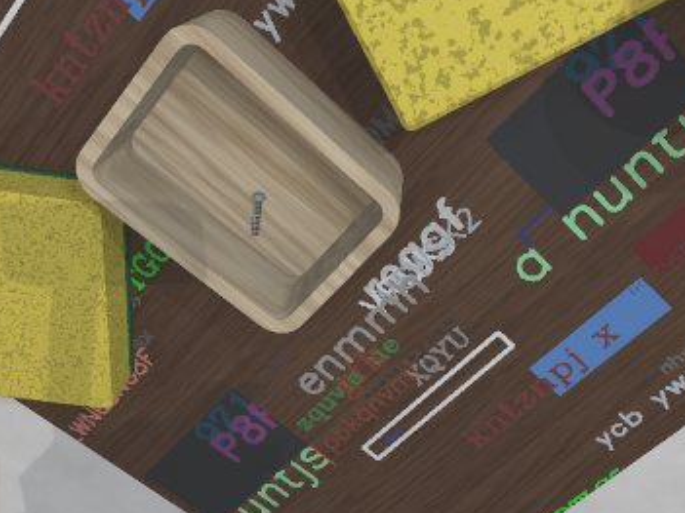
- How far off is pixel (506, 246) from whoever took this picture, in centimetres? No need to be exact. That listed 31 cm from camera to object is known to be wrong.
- ~32 cm.
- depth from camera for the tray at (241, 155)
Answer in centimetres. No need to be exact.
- ~31 cm.
